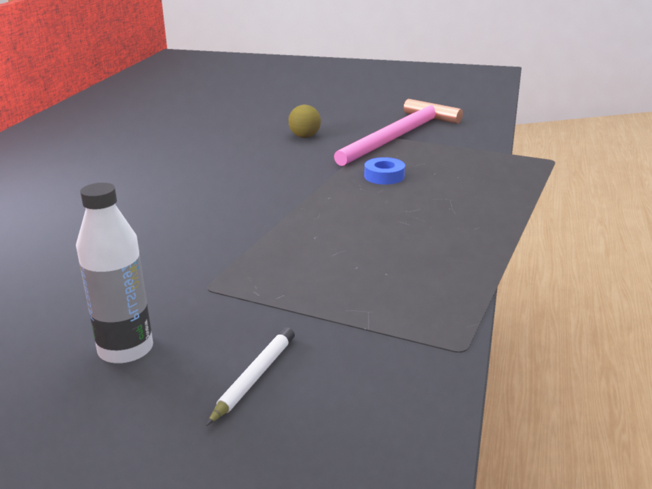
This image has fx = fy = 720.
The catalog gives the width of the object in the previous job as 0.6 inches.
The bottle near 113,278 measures 2.1 inches across.
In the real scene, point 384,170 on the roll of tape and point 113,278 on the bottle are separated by 20.5 inches, point to point.
